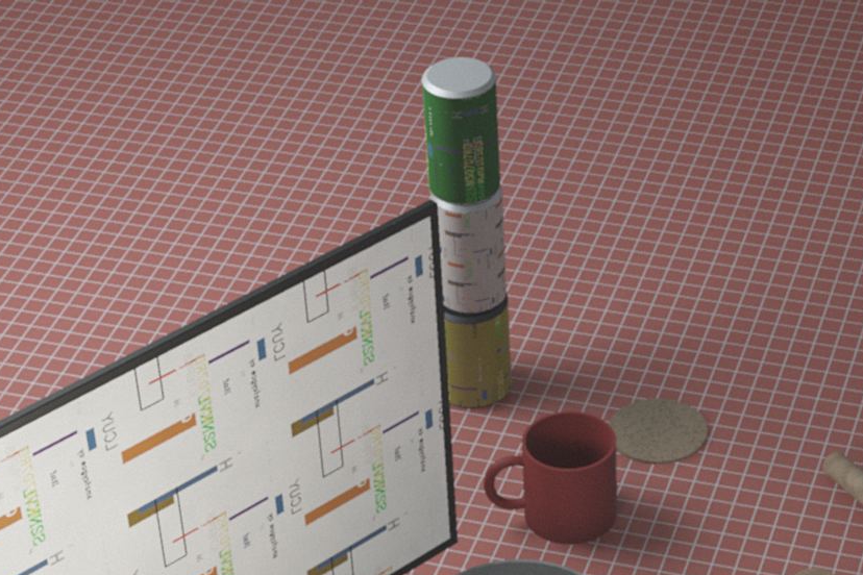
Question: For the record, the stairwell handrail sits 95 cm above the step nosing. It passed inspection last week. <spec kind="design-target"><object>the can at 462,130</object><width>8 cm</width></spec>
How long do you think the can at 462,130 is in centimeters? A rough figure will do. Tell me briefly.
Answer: About 13 cm, I think.

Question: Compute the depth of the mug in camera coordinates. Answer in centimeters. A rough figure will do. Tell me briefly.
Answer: Looks like 231 cm.

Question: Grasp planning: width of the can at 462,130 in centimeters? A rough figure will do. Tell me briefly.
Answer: The can at 462,130: about 6 cm.

